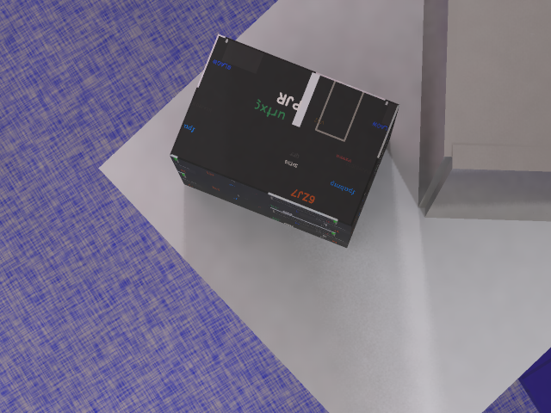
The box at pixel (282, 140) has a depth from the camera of 1254 millimeters.
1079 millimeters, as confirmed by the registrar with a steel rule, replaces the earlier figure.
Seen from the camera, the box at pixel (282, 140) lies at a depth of 1079 millimeters.
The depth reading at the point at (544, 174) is 989 millimeters.
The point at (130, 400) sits 1841 millimeters from the camera.
